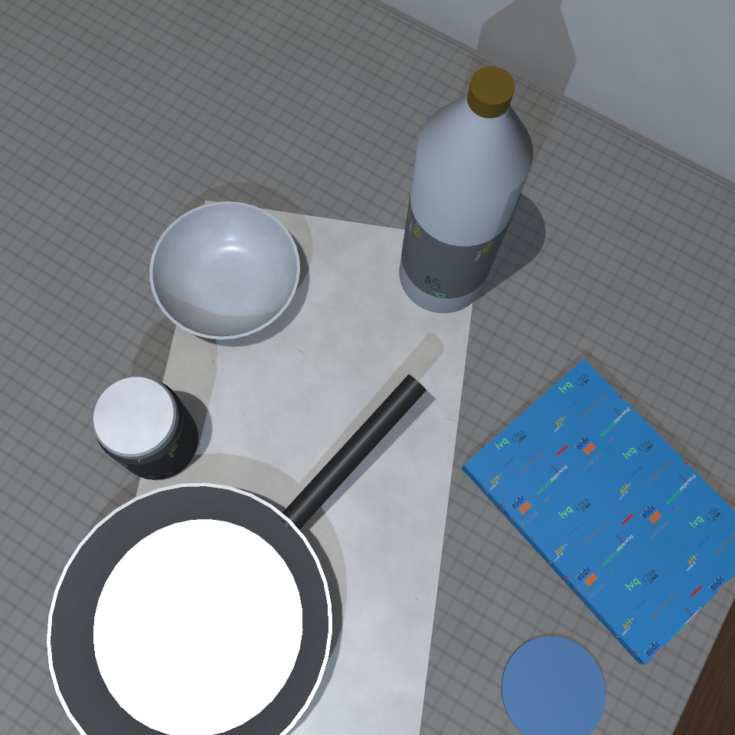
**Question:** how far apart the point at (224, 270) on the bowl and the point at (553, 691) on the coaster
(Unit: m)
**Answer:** 0.505 m

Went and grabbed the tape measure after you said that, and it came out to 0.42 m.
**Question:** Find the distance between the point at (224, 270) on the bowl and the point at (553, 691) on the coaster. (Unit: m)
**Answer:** 0.42 m

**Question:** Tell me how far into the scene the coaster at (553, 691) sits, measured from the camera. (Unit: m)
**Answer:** 0.618 m

